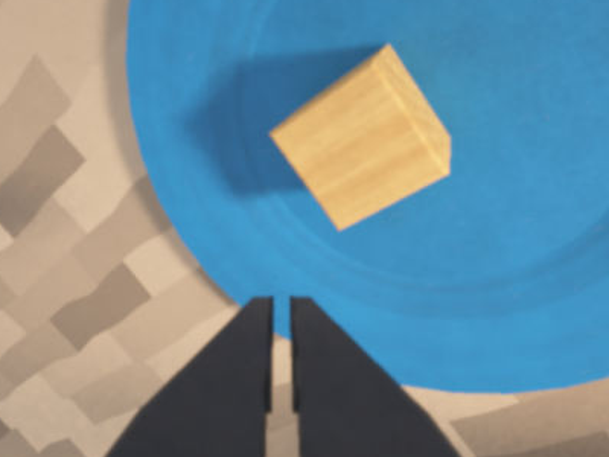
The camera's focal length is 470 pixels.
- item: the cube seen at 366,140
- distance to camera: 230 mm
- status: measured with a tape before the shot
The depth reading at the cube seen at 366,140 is 230 mm.
